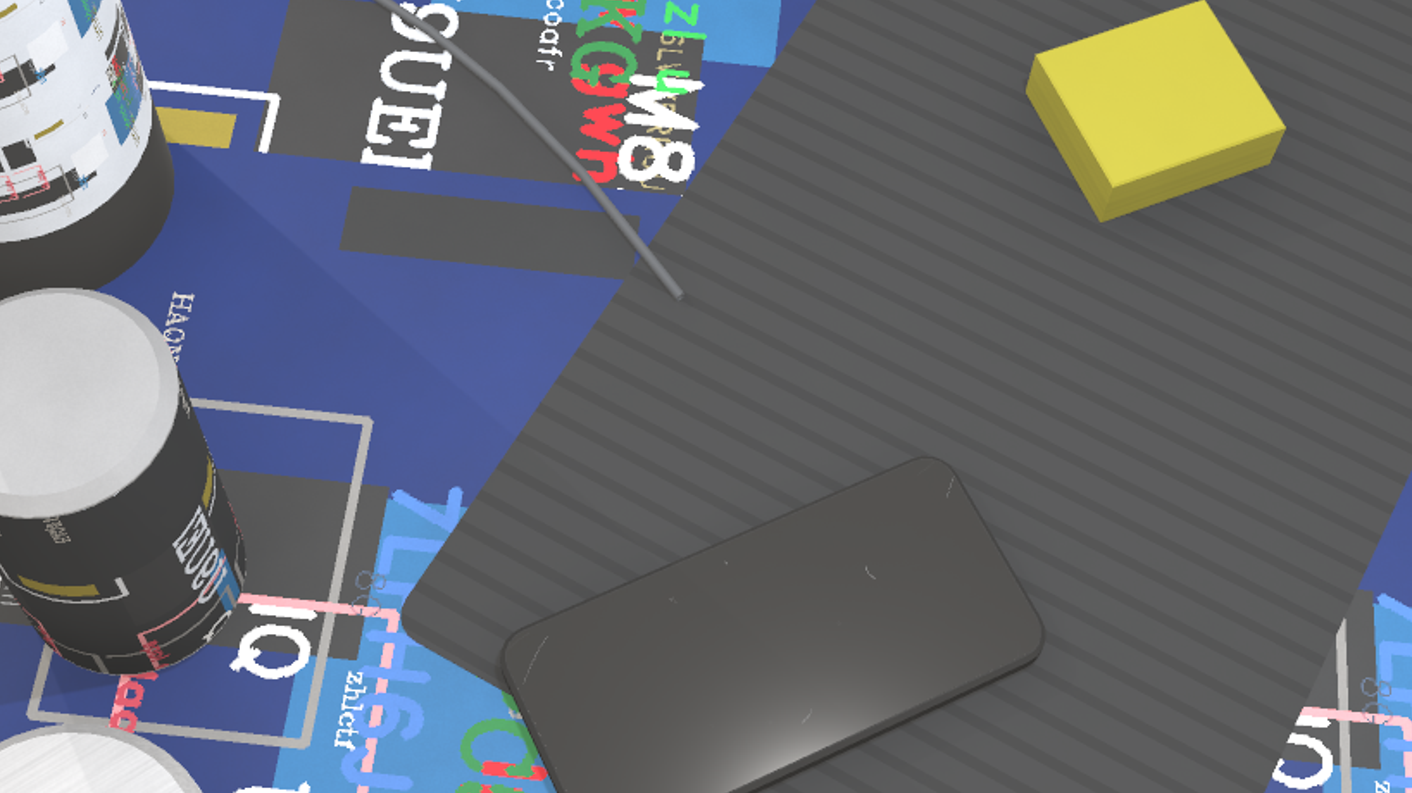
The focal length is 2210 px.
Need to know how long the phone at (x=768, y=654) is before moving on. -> Around 153mm long.
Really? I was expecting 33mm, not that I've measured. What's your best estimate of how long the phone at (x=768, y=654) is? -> close to 153mm
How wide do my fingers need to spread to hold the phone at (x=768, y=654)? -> My estimate is 74mm.
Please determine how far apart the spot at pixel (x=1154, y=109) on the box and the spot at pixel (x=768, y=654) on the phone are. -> Somewhere around 229mm.
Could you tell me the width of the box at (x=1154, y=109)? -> Approximately 70mm.
